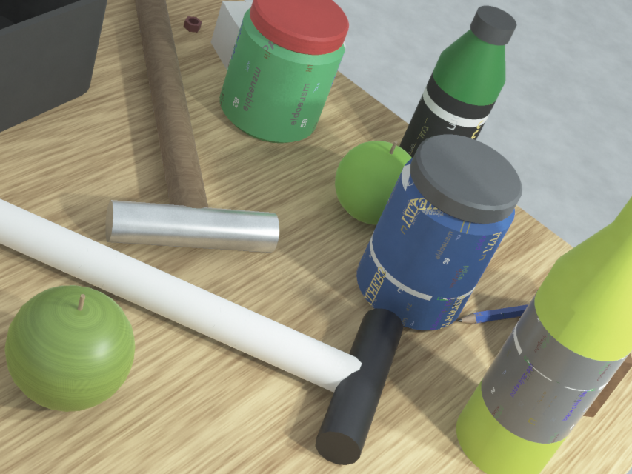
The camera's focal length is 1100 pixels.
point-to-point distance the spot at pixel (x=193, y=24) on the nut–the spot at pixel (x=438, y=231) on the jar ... 34 cm
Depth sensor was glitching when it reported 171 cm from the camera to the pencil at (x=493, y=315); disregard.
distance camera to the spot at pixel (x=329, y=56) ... 79 cm
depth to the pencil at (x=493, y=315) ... 75 cm
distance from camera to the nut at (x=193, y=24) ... 91 cm
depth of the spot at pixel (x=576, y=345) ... 58 cm
